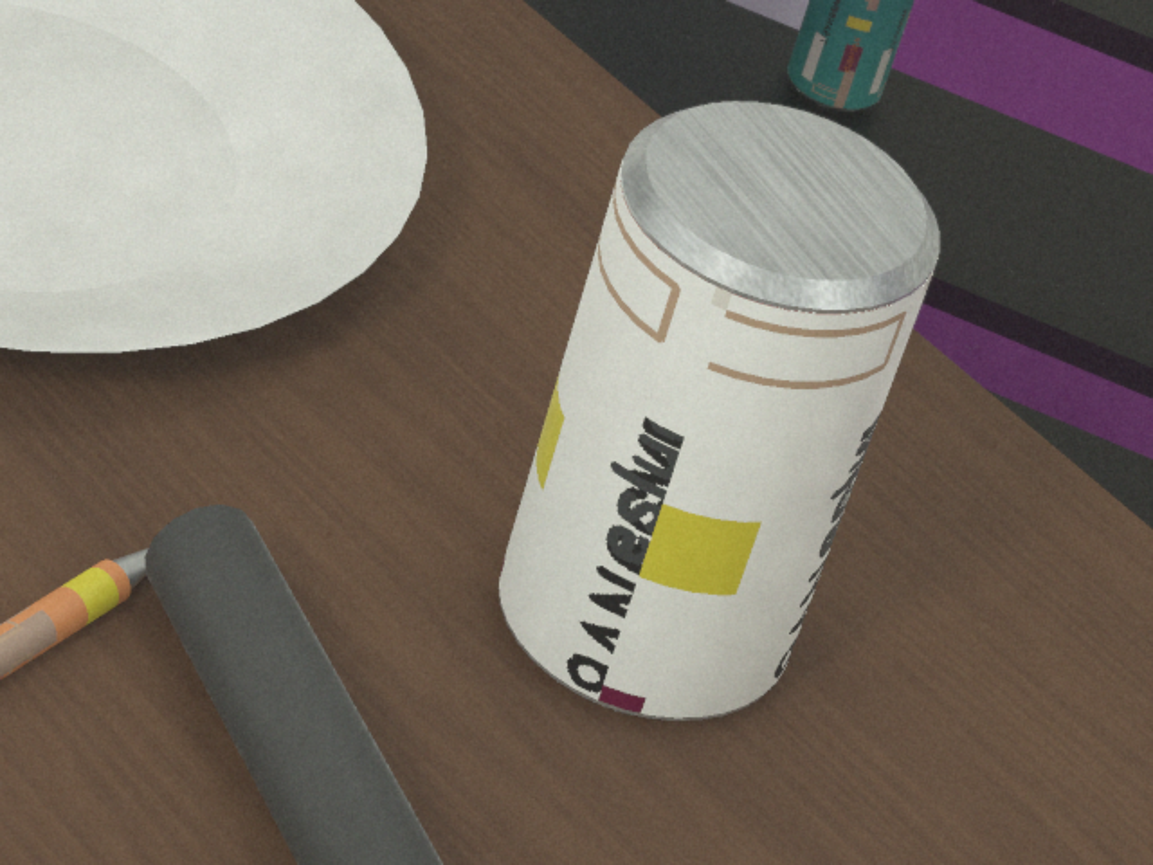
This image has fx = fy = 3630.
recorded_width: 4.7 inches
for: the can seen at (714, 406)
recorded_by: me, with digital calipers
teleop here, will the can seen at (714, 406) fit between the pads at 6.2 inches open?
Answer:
Yep.
